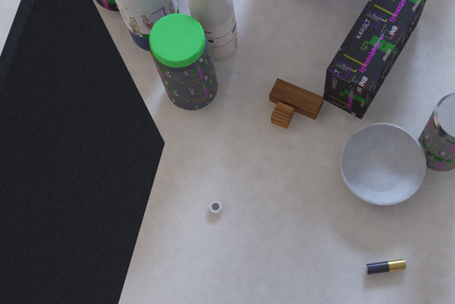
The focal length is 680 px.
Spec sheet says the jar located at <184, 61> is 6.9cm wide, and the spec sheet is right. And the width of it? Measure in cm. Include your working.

Actual size ≈ 6.9 cm (as stated)
Answer: 6.9 cm
